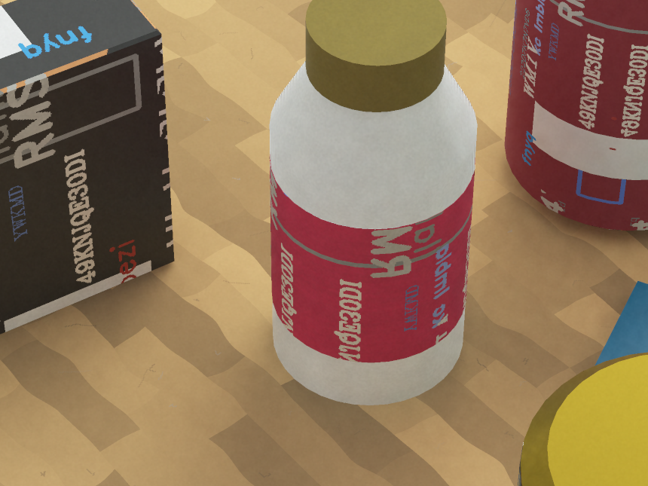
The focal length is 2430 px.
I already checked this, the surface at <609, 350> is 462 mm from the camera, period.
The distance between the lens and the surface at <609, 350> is 462 mm.
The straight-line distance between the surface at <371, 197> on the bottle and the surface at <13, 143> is 68 mm.
